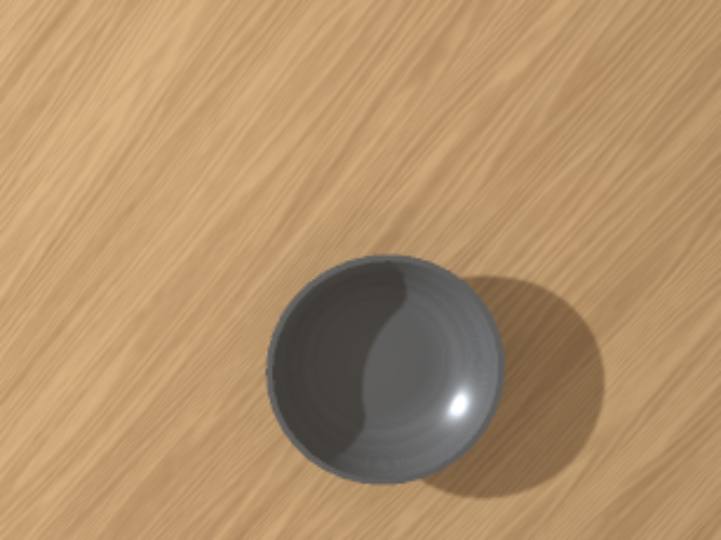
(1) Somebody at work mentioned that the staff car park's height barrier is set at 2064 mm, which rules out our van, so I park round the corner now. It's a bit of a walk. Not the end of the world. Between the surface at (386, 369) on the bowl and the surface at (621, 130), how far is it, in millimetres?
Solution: 151 mm
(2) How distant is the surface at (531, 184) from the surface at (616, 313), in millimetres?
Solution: 74 mm
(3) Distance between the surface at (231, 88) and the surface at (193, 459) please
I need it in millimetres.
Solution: 176 mm
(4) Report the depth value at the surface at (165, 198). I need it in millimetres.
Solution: 408 mm
